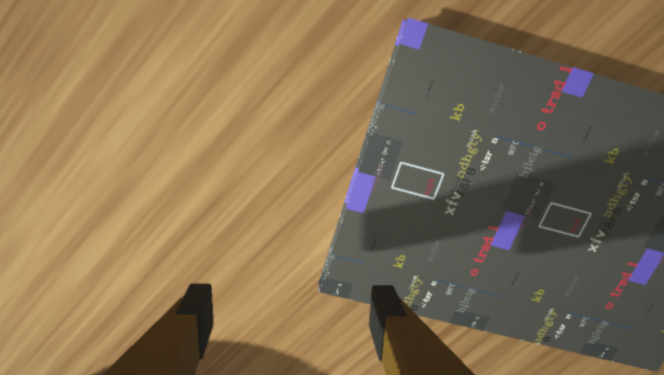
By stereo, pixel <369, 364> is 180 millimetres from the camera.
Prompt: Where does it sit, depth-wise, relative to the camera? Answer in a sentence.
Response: Measured from the camera, pixel <369, 364> is 180 millimetres away.

